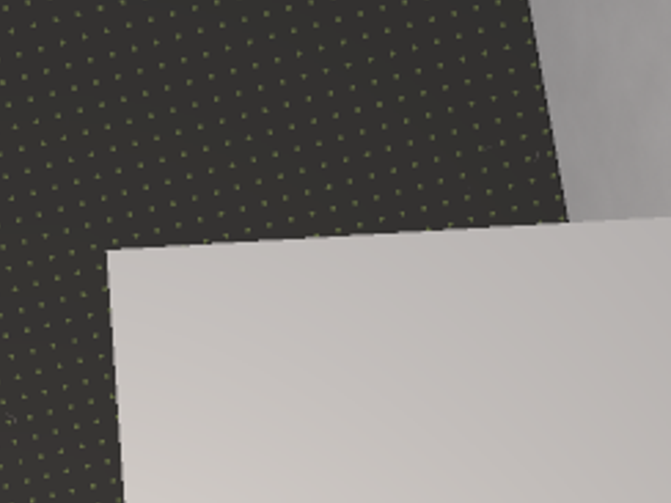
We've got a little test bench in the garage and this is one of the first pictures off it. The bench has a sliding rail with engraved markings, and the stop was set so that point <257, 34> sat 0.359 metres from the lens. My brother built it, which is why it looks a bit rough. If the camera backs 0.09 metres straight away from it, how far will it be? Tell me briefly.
That would be 0.449 metres.

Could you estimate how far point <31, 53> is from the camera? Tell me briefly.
The distance from the camera to point <31, 53> is 0.343 metres.

